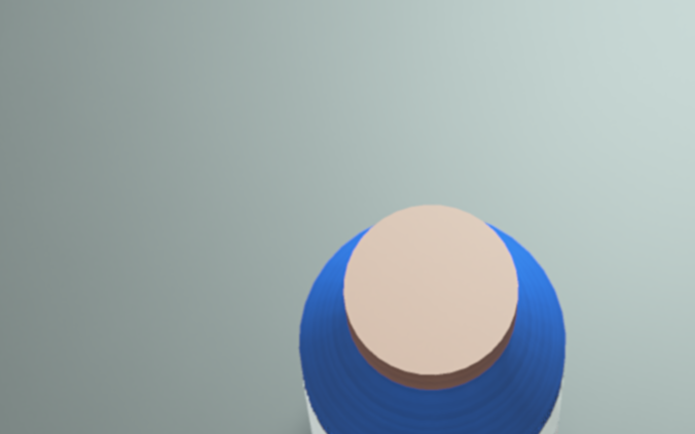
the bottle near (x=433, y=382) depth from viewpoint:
0.76 m
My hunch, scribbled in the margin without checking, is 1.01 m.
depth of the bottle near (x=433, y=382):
0.76 m
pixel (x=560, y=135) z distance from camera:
0.91 m
